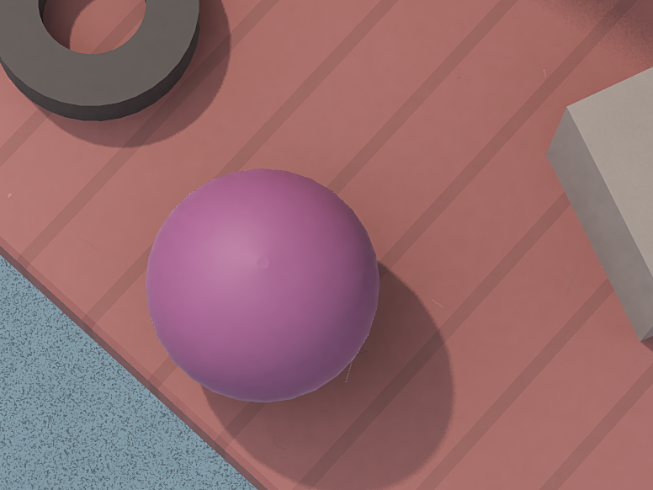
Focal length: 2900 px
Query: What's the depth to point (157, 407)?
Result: 173.2 cm
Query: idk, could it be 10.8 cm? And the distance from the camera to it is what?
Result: 173.2 cm
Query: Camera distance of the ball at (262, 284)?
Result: 79.5 cm
